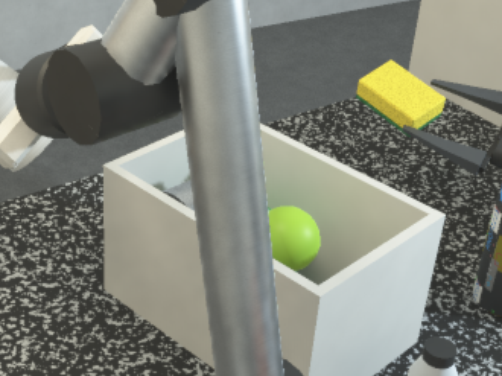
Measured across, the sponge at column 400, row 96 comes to 0.068 m.
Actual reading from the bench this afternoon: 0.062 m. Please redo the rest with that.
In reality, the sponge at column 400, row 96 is 0.062 m wide.
